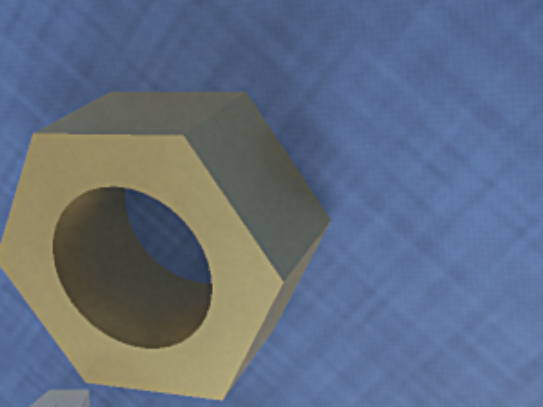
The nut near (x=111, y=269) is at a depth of 12 cm.
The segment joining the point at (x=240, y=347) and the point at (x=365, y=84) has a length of 3 cm.
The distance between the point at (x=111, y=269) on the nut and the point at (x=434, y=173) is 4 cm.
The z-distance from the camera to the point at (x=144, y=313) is 11 cm.
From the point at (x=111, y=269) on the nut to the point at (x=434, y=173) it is 4 cm.
